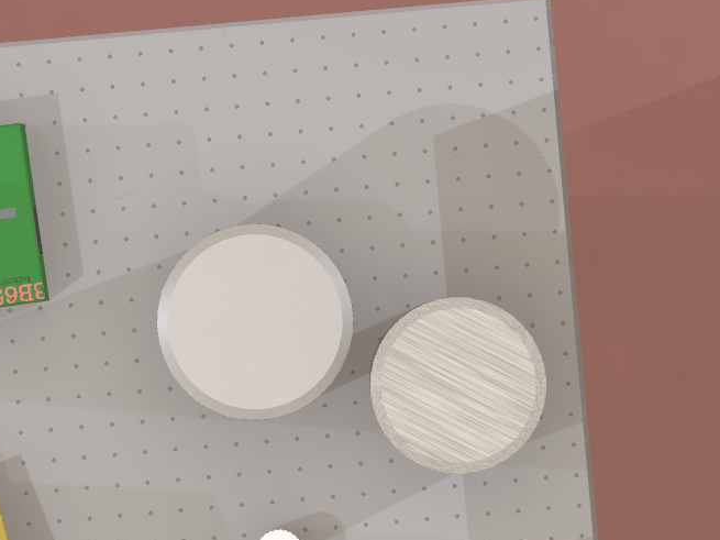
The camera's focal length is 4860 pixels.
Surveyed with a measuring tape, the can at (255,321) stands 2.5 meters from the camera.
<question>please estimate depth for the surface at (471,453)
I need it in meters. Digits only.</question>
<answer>2.48</answer>
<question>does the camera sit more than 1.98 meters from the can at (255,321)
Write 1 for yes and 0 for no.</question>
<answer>1</answer>
